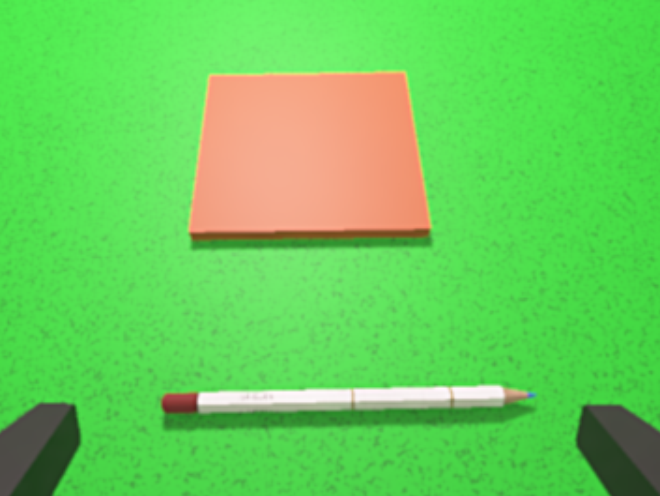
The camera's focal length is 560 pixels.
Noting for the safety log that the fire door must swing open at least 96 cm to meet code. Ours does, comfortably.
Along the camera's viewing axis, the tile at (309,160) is 26.3 cm out.
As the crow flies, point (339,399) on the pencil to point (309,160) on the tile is 11.7 cm.
